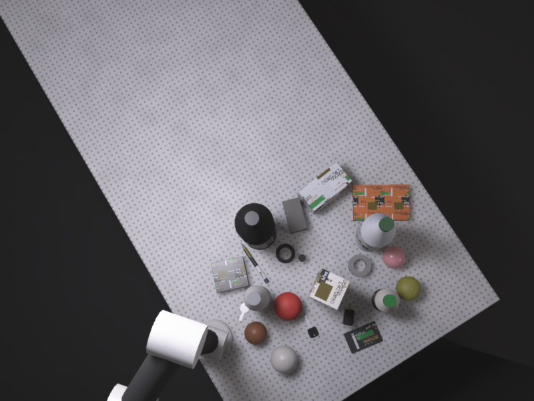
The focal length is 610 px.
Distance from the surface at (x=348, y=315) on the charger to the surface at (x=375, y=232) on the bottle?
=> approx. 27cm
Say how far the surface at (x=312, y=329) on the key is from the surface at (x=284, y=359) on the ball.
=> approx. 12cm
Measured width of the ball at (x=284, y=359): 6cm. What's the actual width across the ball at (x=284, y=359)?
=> 6cm
